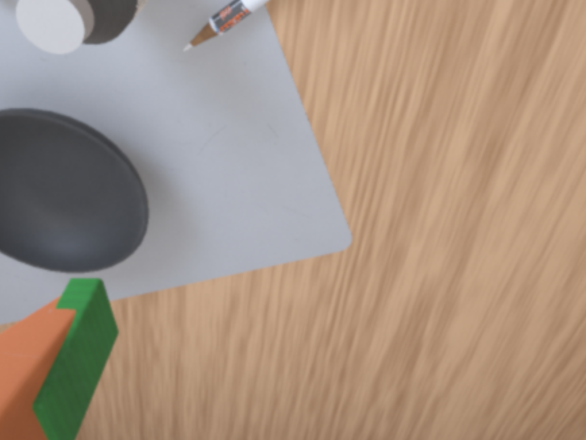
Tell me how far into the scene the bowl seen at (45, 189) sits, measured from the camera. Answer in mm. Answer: 491 mm
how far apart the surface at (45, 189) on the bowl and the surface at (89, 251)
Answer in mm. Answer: 60 mm
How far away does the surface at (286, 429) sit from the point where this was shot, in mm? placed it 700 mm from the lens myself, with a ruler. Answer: 700 mm
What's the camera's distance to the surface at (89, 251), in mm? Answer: 507 mm
